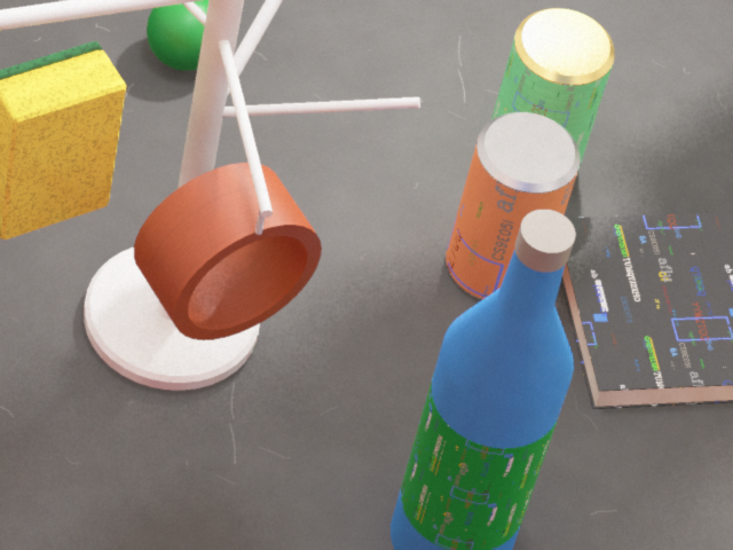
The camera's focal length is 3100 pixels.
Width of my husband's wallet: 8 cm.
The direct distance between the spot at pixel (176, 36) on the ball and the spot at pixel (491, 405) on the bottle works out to 45 cm.
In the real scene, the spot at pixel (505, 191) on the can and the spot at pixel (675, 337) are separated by 16 cm, point to point.
